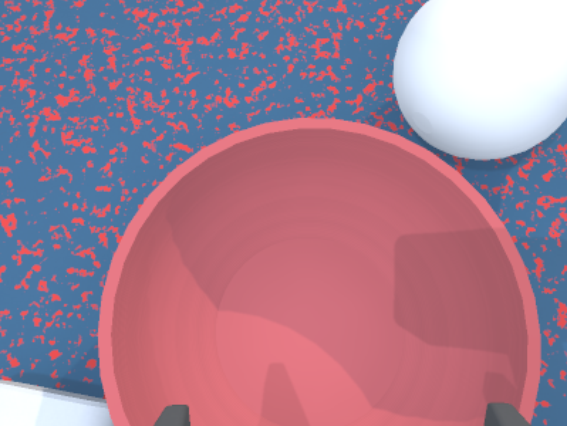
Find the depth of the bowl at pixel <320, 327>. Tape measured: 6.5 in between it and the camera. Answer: 6.5 in.
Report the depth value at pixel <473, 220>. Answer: About 5.7 in.
